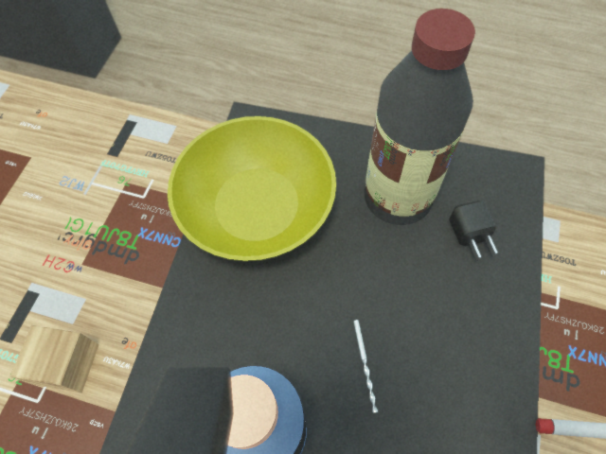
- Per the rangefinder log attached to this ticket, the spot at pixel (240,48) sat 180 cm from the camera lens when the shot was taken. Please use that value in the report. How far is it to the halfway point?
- Going by the figure you gave, it's 90 cm.
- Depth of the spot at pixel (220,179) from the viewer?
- 44.7 cm from the camera.
